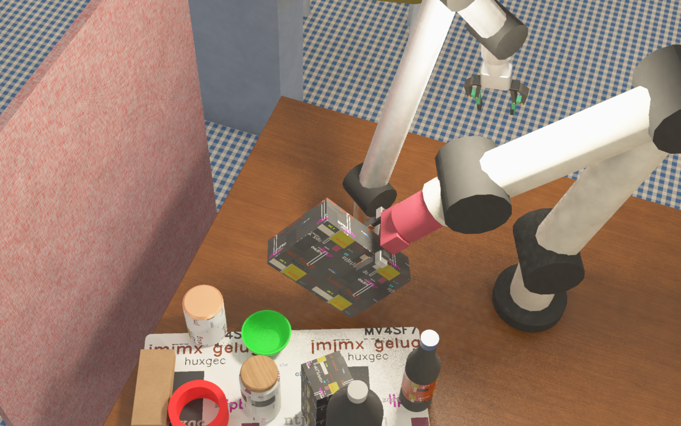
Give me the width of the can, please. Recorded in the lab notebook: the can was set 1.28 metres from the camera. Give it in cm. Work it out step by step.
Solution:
Depth = 128.0 cm (given)
Opposite edges: (186, 319), (224, 311)
Apparent span = √((224 - 186)² + (319 - 311)²) = 39 px
Focal length ≈ 890 px
Physical span = depth · apparent span / focal length = 128.0 · 39 / 890 = 5.6 cm
